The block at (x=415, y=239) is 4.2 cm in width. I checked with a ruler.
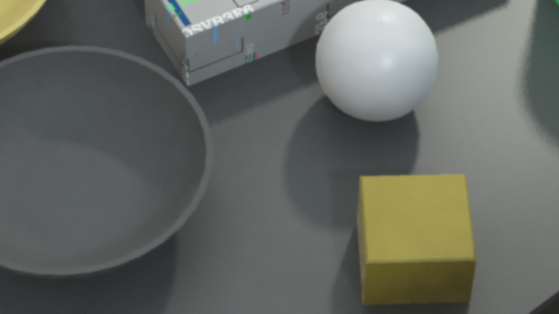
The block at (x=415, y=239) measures 4.2 cm across.
